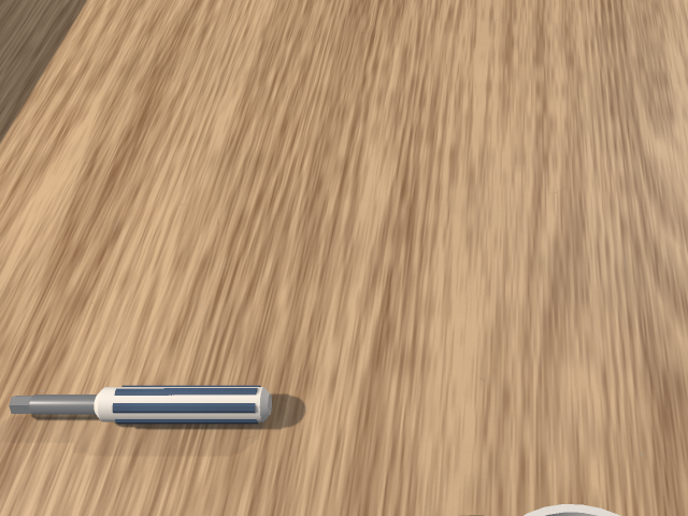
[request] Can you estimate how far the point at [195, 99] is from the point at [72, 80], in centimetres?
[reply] ~9.1 centimeters.
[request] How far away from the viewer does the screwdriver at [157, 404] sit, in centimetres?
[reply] ~32.3 centimeters.
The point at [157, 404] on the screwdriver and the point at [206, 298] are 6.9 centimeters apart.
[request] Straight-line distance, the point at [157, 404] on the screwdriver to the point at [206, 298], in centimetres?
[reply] 6.9 centimeters.
